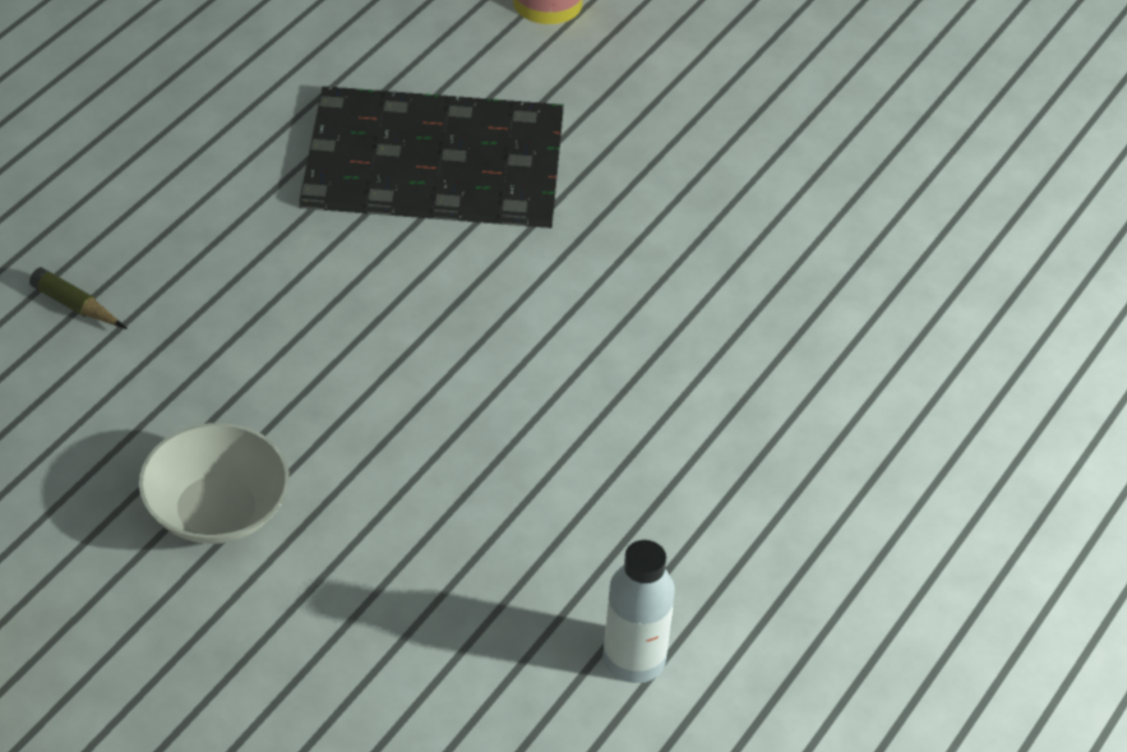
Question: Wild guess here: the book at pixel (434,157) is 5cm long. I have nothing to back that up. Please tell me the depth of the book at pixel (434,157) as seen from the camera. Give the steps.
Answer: Actual size ≈ 22.3 cm
Opposite edges: (310, 146), (557, 166)
Size in the image = sqrt((557 - 310)^2 + (166 - 146)^2) = 248 px
Focal length ≈ 2560 px
Depth = focal length * actual size / size in the image = 2560 * 22.3 / 248 = 230.2 cm
